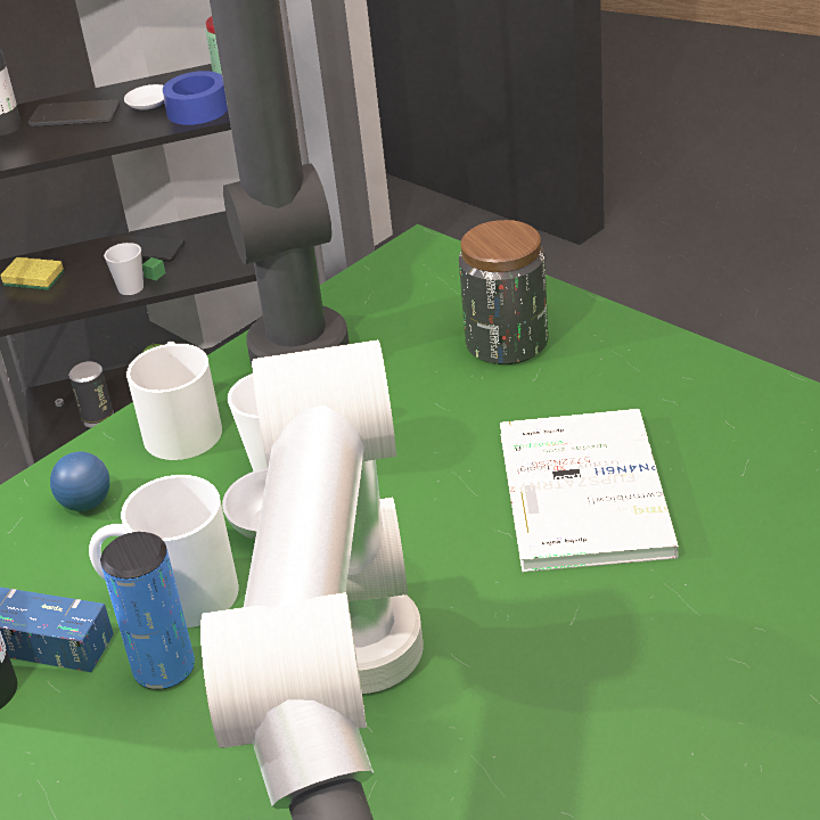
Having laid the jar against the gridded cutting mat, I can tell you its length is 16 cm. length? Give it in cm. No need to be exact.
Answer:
16 cm
